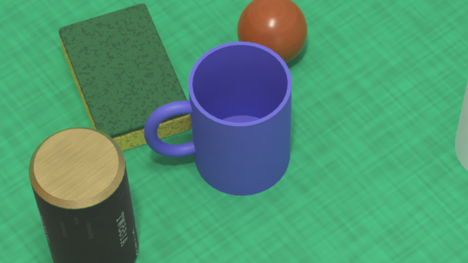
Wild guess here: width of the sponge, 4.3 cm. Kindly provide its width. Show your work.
Distance ≈ 110.0 cm
Opposite edges: (80, 94), (169, 59)
Size in pixels = √((169 - 80)² + (94 - 59)²) = 96 px
Focal length ≈ 1390 px
Real size = distance × size in pixels / focal length = 110.0 × 96 / 1390 = 7.6 cm
